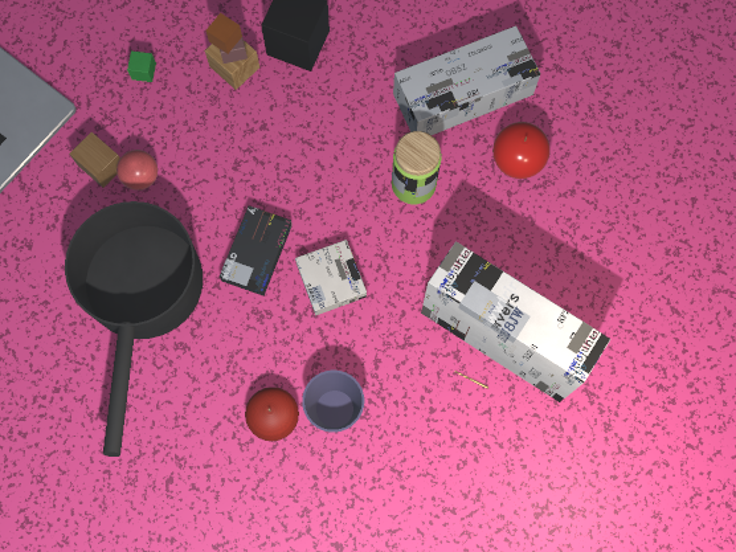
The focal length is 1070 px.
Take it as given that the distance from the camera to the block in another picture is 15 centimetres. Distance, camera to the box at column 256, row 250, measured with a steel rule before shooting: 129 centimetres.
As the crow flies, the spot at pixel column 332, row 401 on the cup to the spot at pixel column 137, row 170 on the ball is 36 centimetres.
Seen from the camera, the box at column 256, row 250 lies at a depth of 129 centimetres.
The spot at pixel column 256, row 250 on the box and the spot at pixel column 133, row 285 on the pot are 16 centimetres apart.
